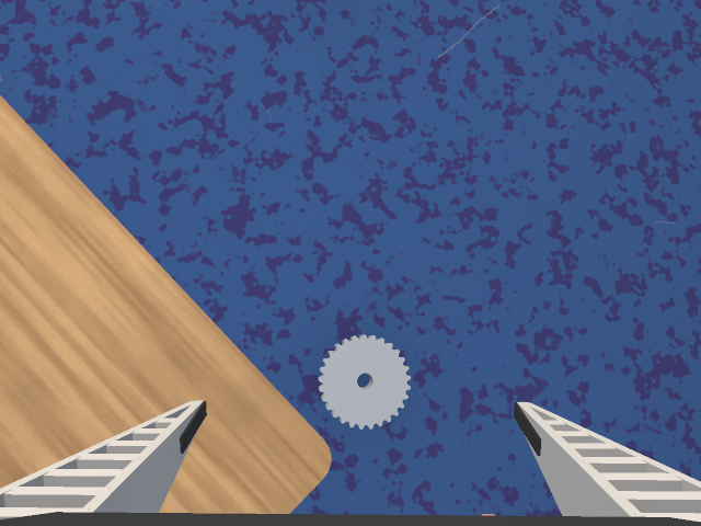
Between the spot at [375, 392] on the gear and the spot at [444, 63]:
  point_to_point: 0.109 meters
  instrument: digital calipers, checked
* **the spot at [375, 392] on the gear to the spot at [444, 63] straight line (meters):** 0.109
